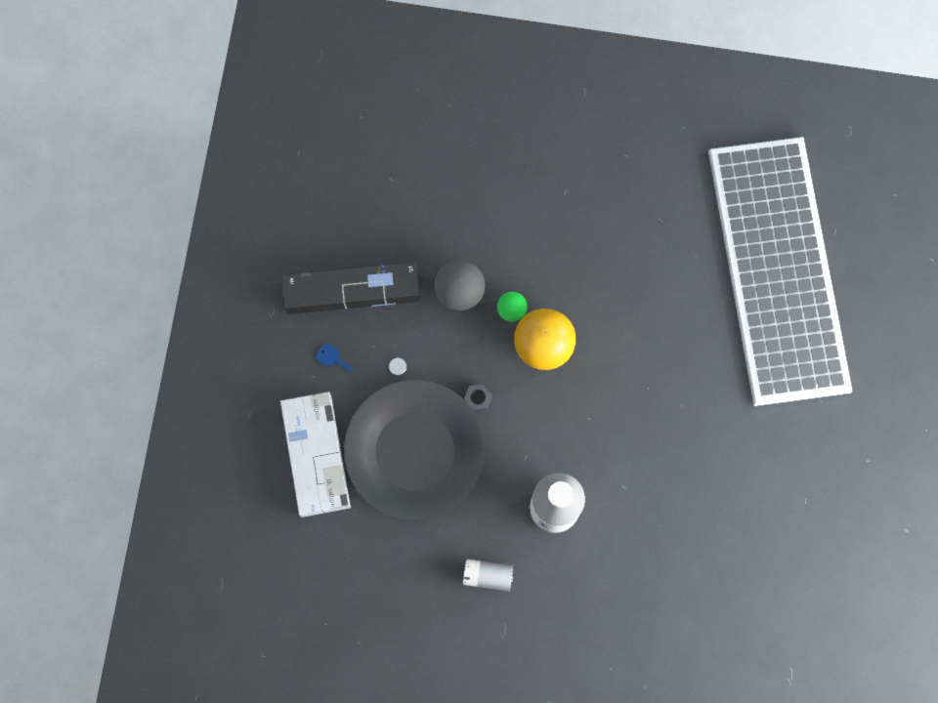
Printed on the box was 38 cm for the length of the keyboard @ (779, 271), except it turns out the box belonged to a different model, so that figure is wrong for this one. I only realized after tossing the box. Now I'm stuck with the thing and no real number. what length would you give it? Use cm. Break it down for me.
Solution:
Distance ≈ 204.6 cm
Edges: (757, 142), (802, 398)
Size in pixels = √((802 − 757)² + (398 − 142)²) = 260 px
Focal length ≈ 1520 px
Real size = distance × size in pixels ÷ focal length = 204.6 × 260 ÷ 1520 = 35.0 cm
